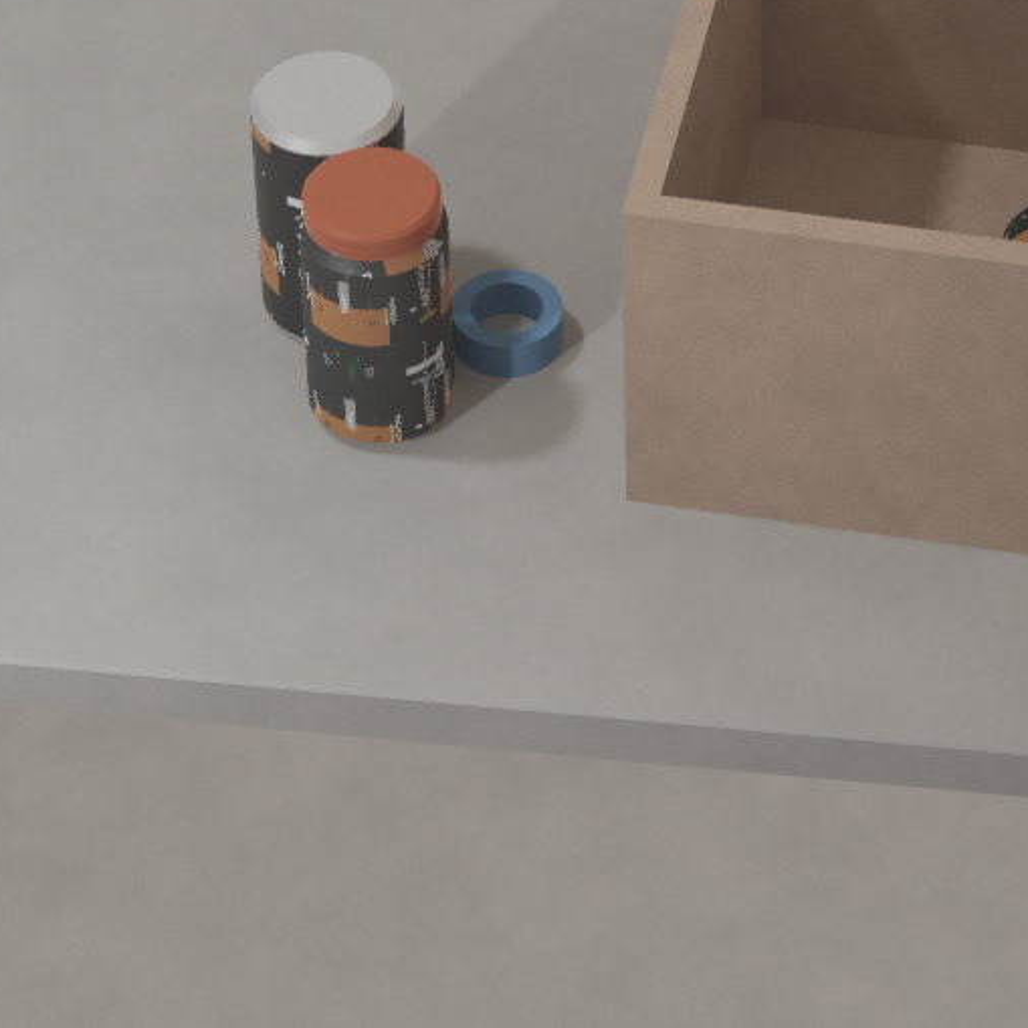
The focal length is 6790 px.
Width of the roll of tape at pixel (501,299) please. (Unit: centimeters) Probably around 5 centimetres.
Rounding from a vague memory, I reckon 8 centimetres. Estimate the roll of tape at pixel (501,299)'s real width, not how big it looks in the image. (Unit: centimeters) 5 centimetres wide.
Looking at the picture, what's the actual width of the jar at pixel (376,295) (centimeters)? 6 centimetres, roughly.
